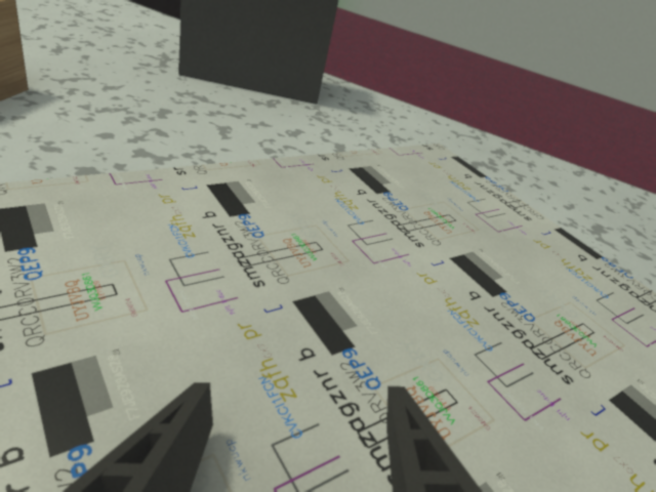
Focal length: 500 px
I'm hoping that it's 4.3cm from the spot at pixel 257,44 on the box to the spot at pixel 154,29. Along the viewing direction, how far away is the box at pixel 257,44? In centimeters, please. 27.3
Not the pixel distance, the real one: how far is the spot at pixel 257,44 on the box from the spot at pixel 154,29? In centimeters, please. 11.4
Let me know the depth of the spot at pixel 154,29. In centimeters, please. 34.3
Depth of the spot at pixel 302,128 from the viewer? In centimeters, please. 26.2
